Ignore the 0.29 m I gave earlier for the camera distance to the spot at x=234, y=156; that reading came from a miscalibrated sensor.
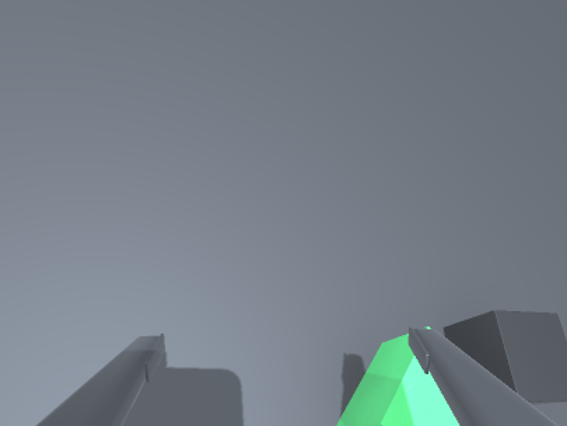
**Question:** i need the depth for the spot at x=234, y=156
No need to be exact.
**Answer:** 0.24 m.

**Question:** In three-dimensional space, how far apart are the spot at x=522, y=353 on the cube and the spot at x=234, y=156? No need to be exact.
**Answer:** 0.18 m.

